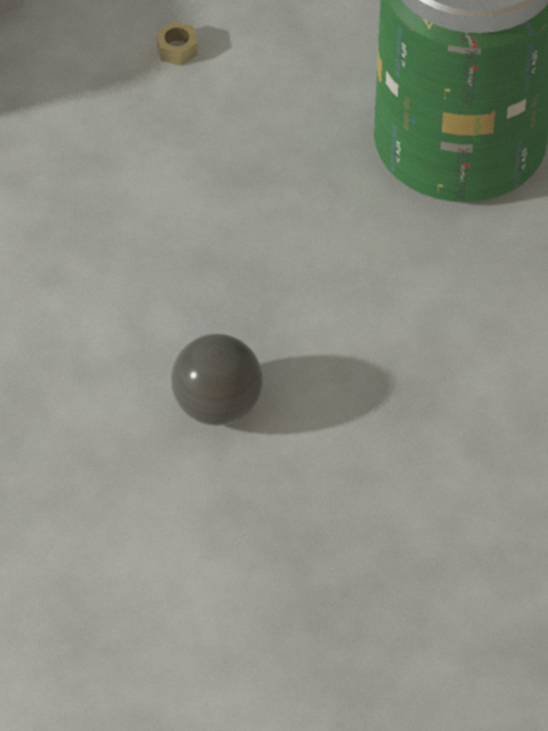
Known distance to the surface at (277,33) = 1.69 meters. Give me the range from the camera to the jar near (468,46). 1.53 meters
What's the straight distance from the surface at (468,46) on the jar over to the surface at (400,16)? 0.04 meters
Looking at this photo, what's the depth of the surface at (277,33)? 1.69 meters
